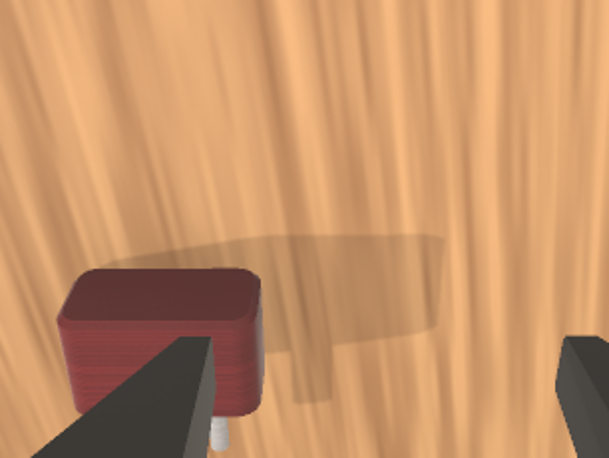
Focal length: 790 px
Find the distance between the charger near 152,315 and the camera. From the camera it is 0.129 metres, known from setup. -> That's 0.129 metres.
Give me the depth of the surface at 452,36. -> That's 0.12 metres.
